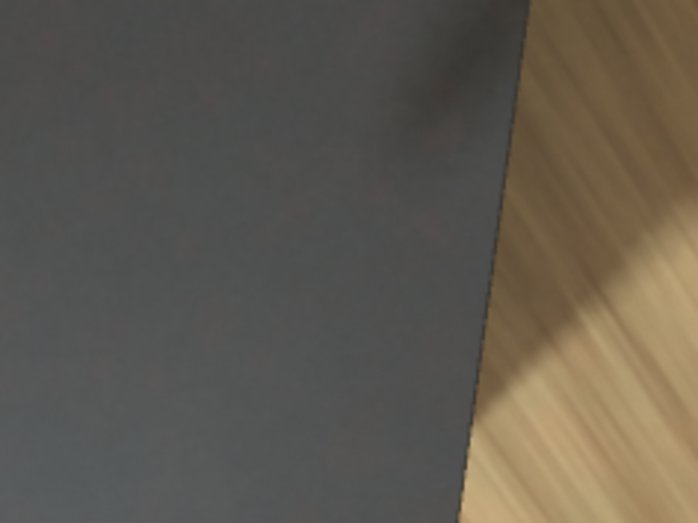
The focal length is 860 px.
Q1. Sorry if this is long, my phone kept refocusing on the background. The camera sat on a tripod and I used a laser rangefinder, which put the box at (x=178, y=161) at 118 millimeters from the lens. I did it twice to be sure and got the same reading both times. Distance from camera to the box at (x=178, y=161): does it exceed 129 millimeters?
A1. No.

